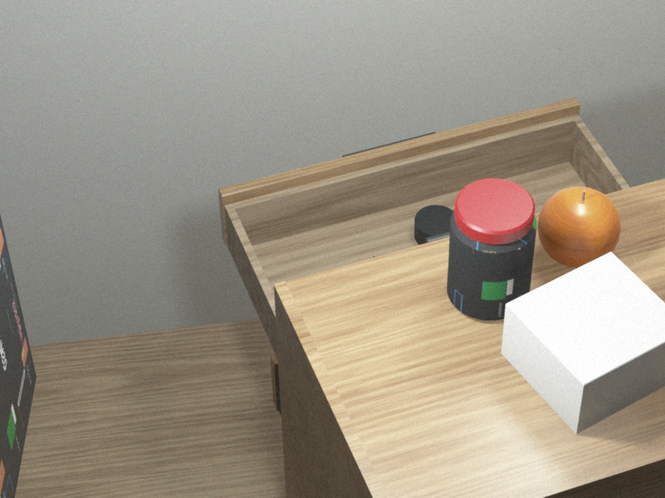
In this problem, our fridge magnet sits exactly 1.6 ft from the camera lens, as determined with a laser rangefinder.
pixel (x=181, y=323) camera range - 7.4 ft
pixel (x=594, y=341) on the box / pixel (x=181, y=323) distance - 3.6 ft
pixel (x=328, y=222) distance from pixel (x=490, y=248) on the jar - 1.3 ft
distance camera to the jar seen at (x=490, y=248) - 4.2 ft
